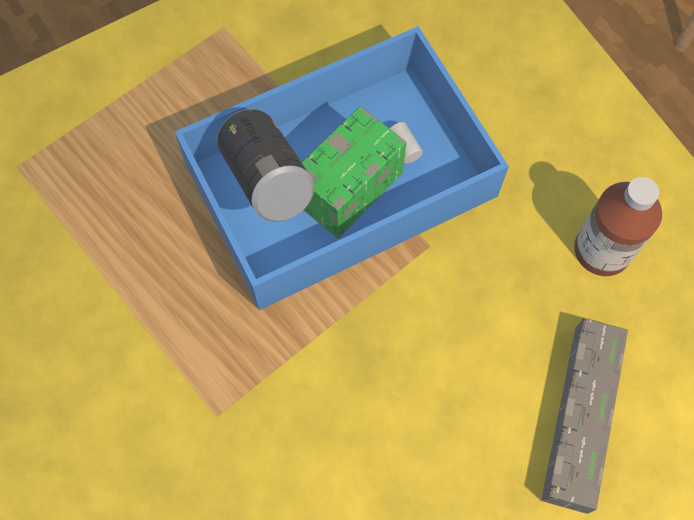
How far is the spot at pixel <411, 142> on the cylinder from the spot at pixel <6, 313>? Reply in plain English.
Between the spot at pixel <411, 142> on the cylinder and the spot at pixel <6, 313>, the distance is 48.3 centimetres.

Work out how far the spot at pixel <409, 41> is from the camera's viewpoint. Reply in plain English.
The distance between the lens and the spot at pixel <409, 41> is 106.3 centimetres.

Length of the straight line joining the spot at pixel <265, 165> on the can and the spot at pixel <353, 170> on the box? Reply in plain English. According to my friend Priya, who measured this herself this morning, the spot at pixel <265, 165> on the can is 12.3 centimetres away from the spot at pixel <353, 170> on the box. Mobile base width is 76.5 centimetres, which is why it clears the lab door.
A string stretched from the spot at pixel <265, 165> on the can to the spot at pixel <353, 170> on the box would measure 12.3 centimetres.

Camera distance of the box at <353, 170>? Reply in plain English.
The z-distance from the camera to the box at <353, 170> is 106.6 centimetres.

